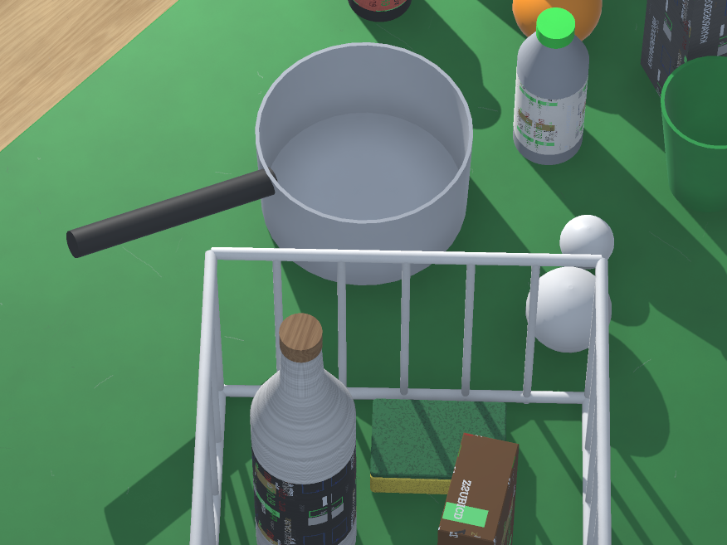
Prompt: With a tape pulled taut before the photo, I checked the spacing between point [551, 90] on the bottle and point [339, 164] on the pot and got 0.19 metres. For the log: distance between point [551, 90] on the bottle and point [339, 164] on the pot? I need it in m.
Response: I'll go with the given 0.19 metres.

